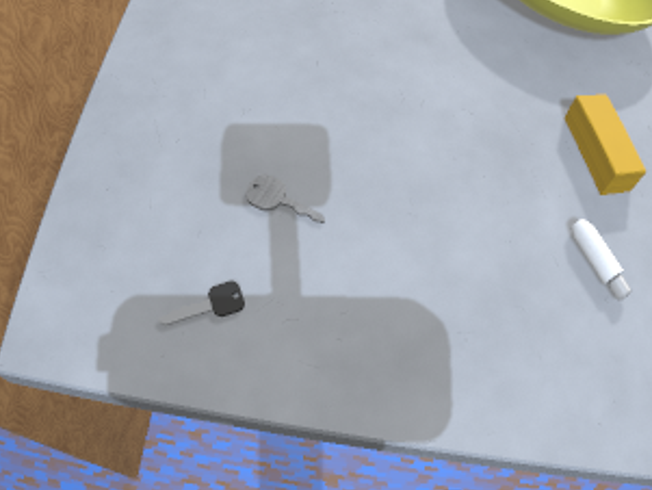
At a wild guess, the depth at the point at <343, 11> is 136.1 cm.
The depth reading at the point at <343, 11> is 45.7 cm.
